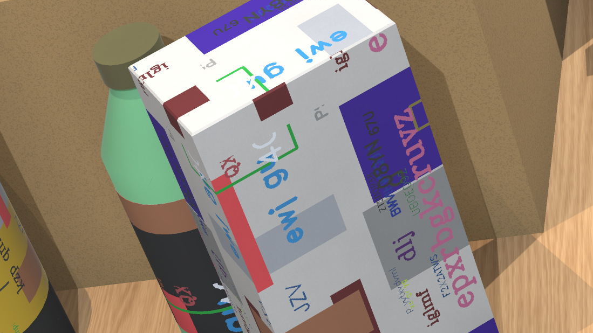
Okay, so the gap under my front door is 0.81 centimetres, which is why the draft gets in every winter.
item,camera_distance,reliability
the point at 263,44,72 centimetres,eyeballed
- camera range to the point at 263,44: 79 centimetres
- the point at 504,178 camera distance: 91.2 centimetres
